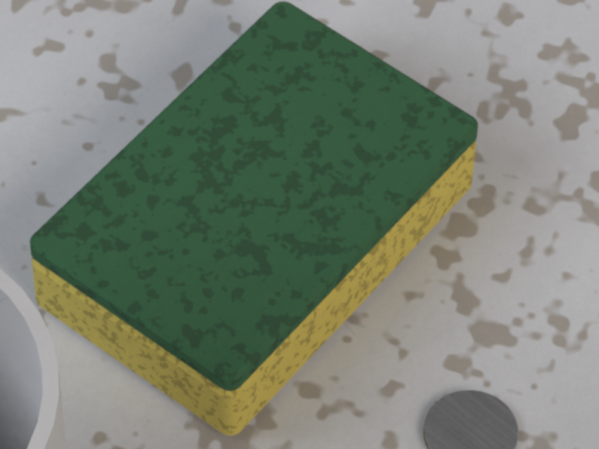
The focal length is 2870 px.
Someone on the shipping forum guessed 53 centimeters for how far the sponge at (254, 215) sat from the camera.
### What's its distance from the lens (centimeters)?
About 63.2 centimeters.

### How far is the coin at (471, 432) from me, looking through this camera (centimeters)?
About 62.8 centimeters.

